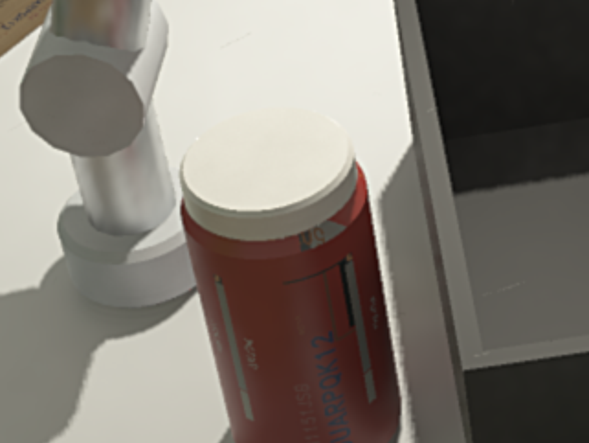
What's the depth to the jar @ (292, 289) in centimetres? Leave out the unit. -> 79.7
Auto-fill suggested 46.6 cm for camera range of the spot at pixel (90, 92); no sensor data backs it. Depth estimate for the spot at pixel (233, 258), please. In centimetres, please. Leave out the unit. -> 79.1
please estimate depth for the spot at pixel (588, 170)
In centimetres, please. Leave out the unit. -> 99.9
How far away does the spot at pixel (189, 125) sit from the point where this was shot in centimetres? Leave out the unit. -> 108.2
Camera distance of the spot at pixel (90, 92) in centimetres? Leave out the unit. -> 89.8
